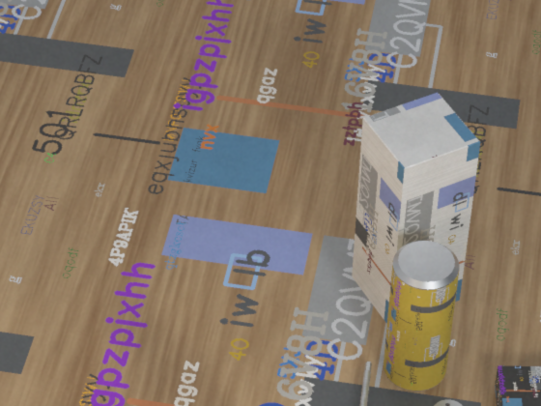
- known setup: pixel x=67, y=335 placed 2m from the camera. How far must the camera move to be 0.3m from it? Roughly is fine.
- That would be 1.7m.
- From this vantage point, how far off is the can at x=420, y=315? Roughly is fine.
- 1.9m from the camera.
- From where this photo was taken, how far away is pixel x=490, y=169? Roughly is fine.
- Depth: 2.2m.
